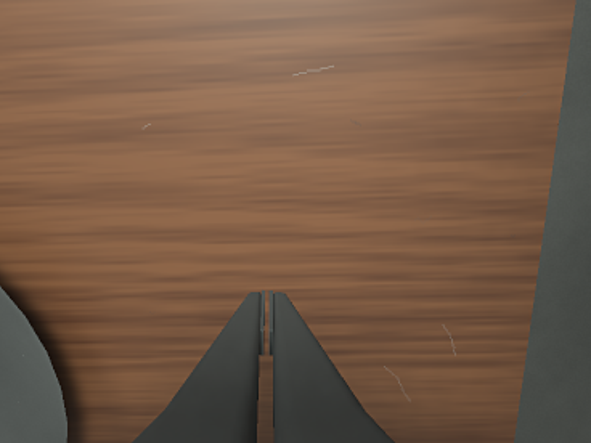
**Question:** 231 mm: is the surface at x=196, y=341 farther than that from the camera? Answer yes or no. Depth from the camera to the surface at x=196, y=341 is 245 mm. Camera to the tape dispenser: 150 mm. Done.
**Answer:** Yes

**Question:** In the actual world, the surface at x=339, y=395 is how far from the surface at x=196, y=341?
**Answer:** It comes to 166 mm.

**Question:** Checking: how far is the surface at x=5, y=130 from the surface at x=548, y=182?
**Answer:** Straight line: 240 mm.

